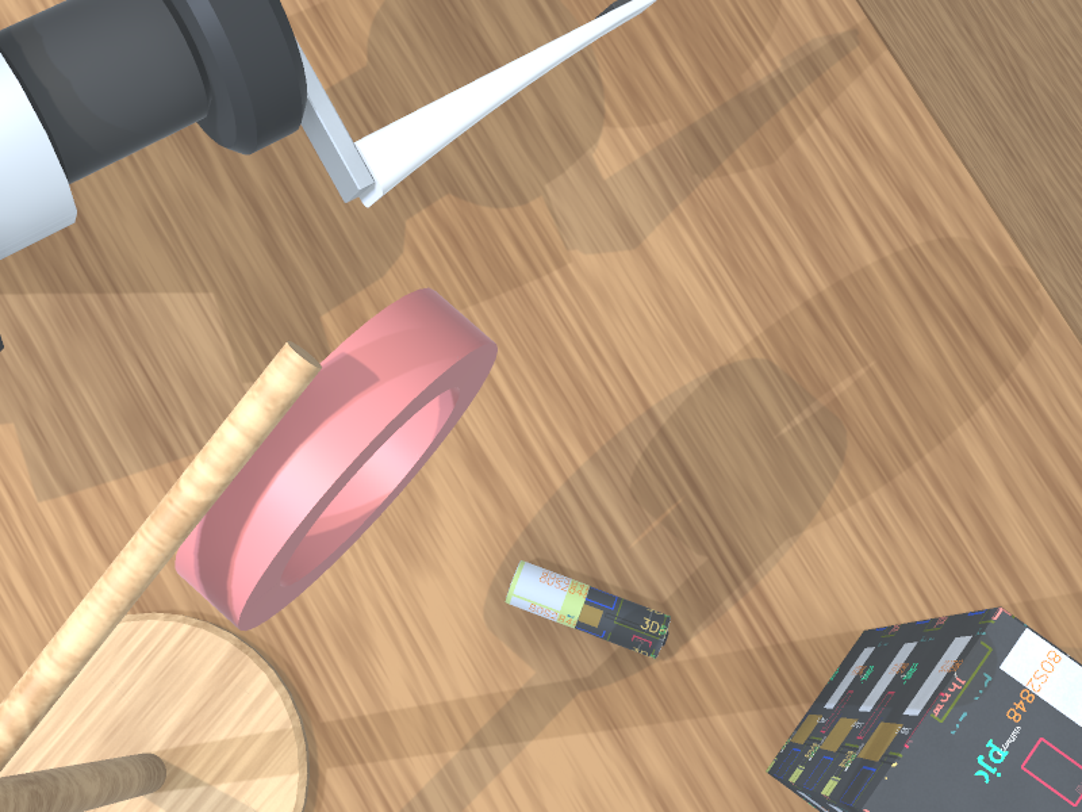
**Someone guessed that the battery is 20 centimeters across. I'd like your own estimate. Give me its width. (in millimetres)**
Probably around 17 mm.

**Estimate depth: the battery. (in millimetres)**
Estimated at 702 mm.

